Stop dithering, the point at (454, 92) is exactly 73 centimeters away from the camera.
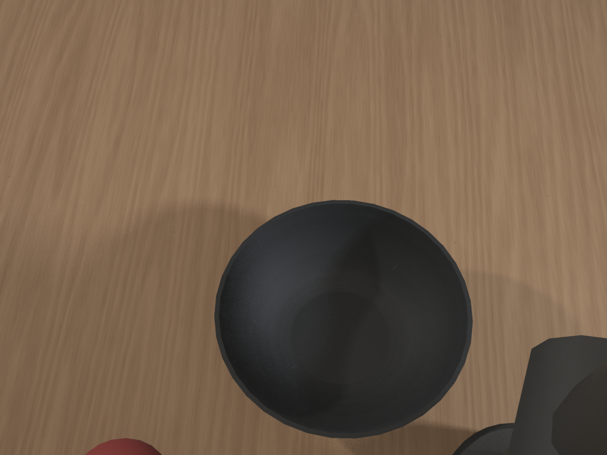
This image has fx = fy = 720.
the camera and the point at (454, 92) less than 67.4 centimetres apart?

Nope

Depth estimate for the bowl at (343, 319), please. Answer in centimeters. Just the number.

60.2

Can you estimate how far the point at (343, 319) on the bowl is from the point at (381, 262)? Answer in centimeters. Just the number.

5.8

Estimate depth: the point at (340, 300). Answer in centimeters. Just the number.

61

